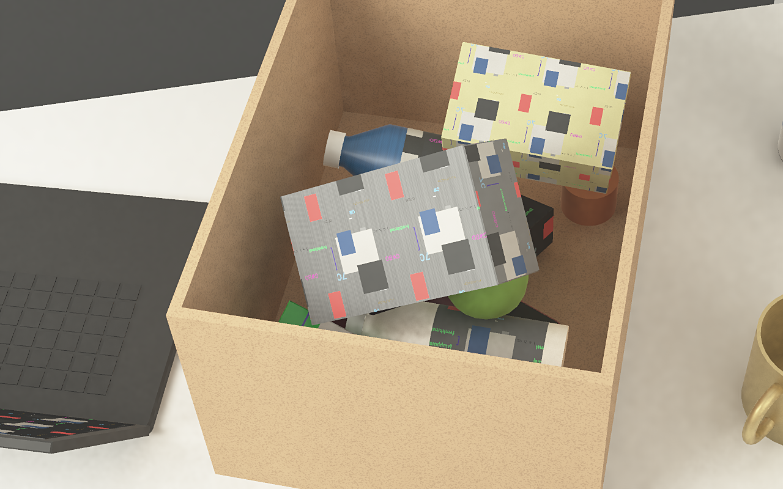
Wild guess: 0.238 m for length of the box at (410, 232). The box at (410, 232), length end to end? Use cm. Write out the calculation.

Depth ≈ 105.8 cm
Opposite edges: (296, 261), (522, 204)
Size in pixels = √((522 − 296)² + (261 − 204)²) = 233 px
Focal length ≈ 1480 px
Actual size = depth × size in pixels / focal length = 105.8 × 233 / 1480 = 16.7 cm
